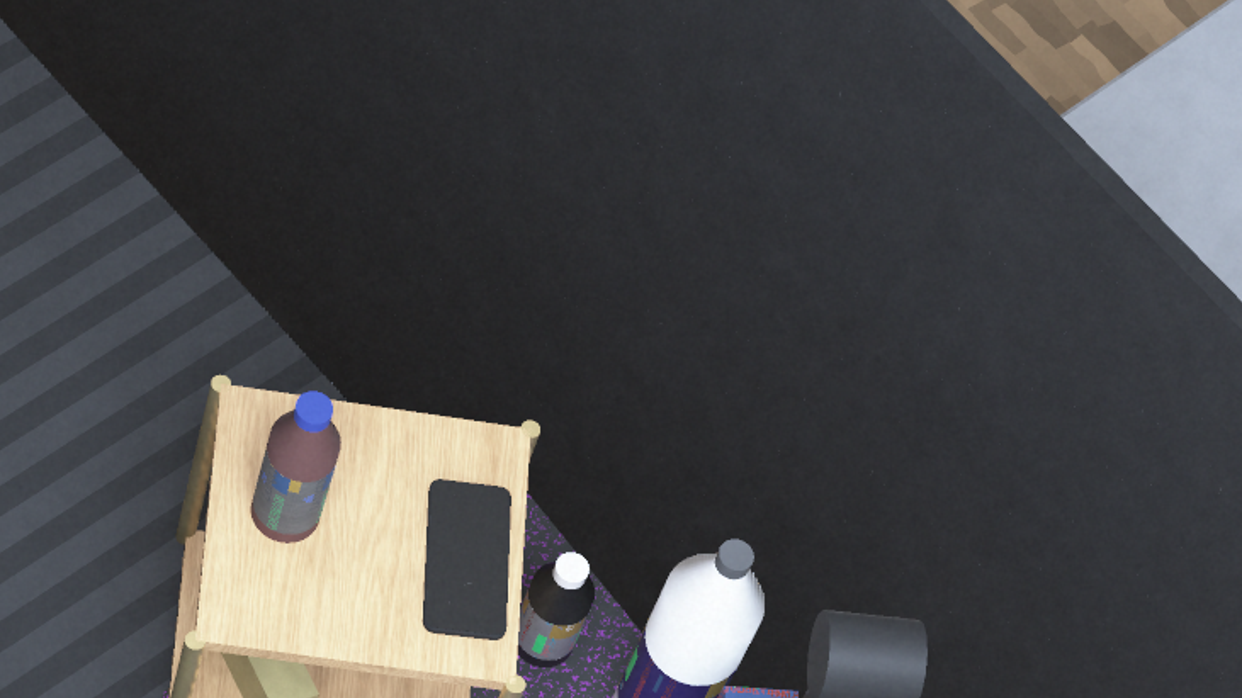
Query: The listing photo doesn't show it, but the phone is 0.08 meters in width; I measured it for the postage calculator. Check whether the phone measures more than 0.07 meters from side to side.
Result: Yes.
